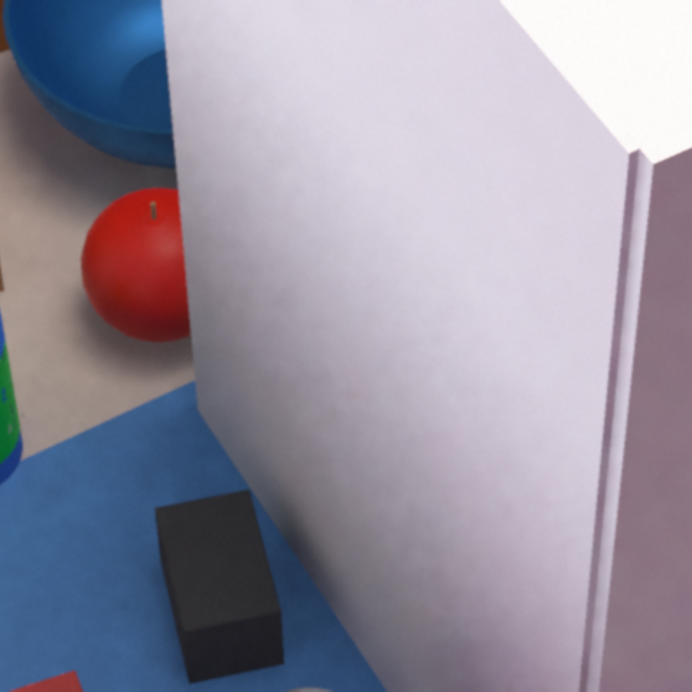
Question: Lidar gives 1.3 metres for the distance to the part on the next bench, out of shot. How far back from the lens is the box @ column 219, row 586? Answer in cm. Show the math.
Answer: True size ≈ 8.1 cm
Edges: (200, 499), (240, 673)
Apparent size = √((240 - 200)² + (673 - 499)²) = 179 px
Focal length ≈ 2870 px
Distance from the camera = focal length · true size / apparent size = 2870 · 8.1 / 179 = 129.9 cm
